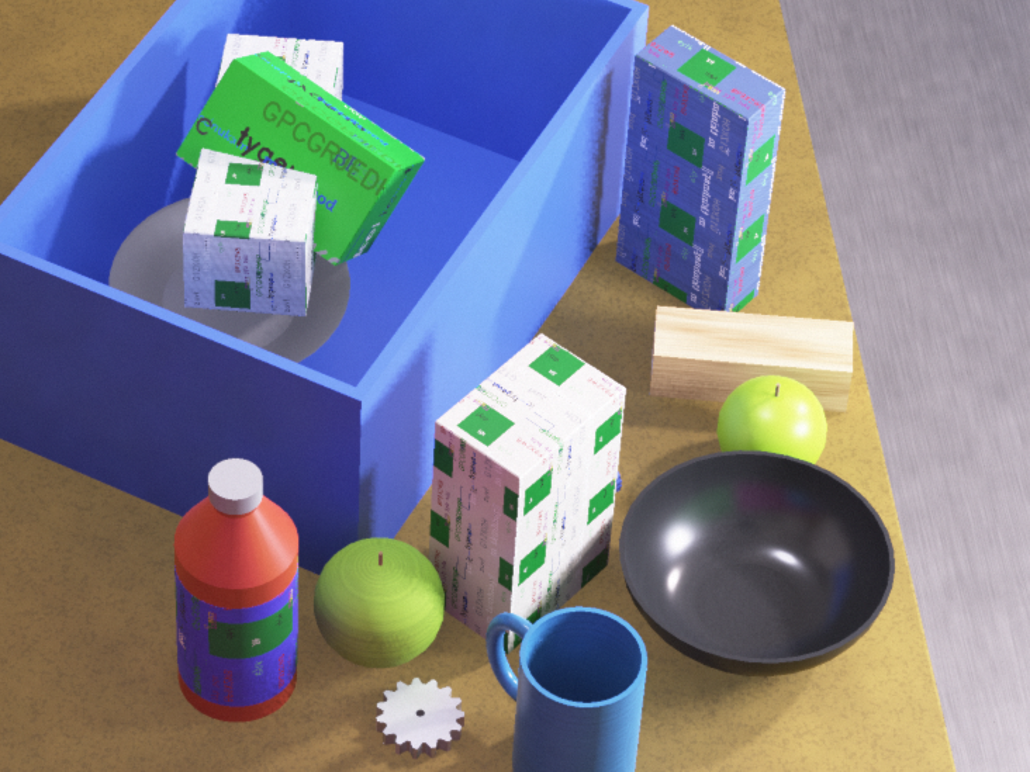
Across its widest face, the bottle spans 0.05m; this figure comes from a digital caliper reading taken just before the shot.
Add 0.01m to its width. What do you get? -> 0.06m
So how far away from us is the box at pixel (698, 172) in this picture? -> about 1.73m
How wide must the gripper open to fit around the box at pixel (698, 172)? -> about 0.07m
